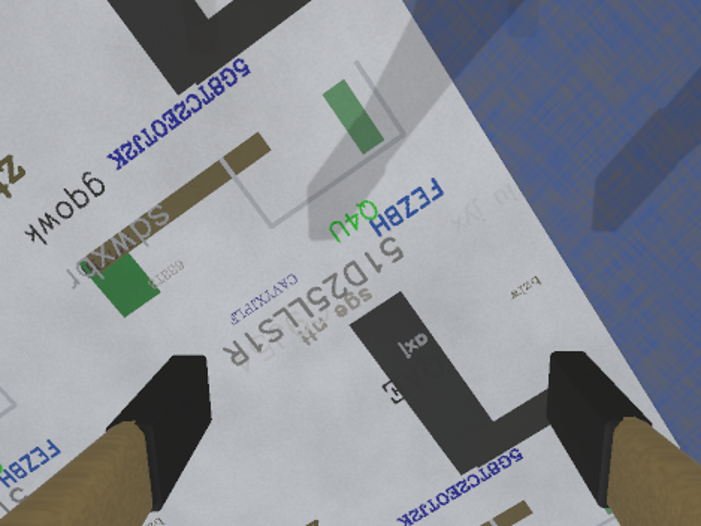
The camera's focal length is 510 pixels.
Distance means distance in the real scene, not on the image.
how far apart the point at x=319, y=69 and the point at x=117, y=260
81 mm.
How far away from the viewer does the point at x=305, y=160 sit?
146 mm.
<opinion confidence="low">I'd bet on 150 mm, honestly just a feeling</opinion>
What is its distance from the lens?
146 mm.
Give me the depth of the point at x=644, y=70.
137 mm.
